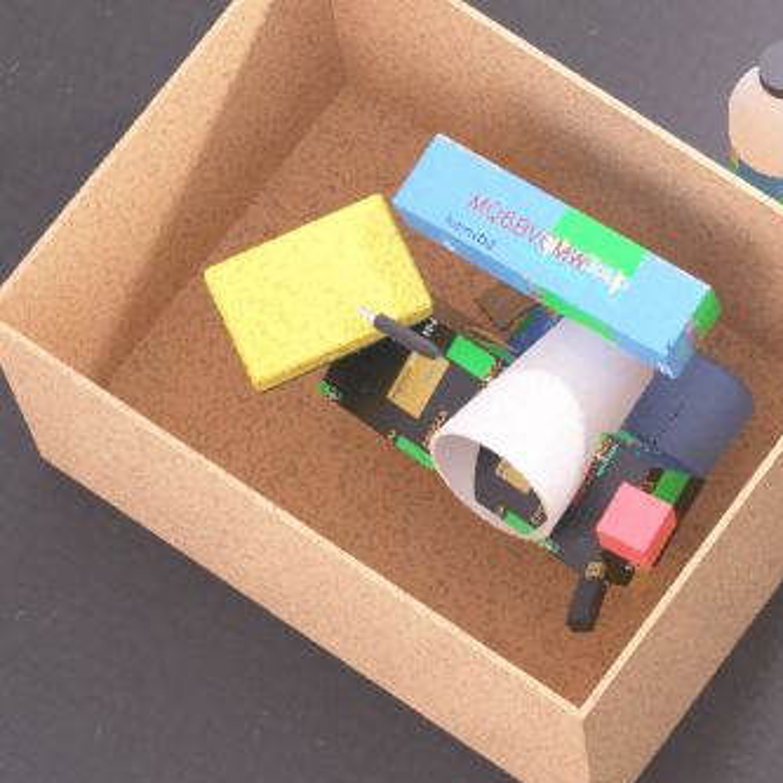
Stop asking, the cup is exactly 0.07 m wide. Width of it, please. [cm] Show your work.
Actual span = 7.0 cm (from the question)
Answer: 7.0 cm
